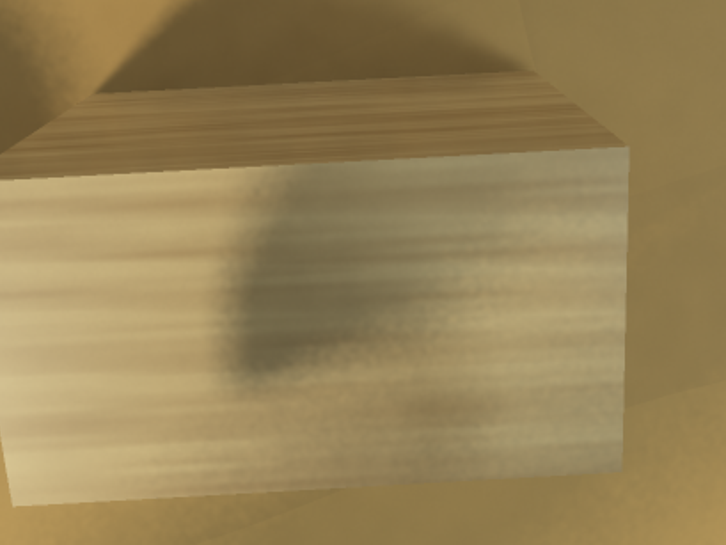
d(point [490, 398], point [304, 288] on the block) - 3.3 centimetres
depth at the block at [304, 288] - 14.4 centimetres
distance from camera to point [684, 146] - 21.5 centimetres
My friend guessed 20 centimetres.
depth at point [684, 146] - 21.5 centimetres
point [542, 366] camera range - 14.9 centimetres
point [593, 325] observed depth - 14.7 centimetres
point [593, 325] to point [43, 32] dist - 12.9 centimetres
